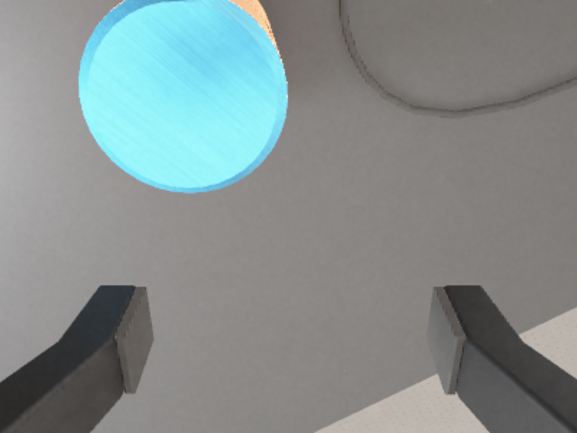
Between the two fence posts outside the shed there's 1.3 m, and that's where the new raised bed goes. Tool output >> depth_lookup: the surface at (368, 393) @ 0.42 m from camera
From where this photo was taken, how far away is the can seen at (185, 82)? 0.193 m.
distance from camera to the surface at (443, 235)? 0.36 m.
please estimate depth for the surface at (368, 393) 0.42 m.
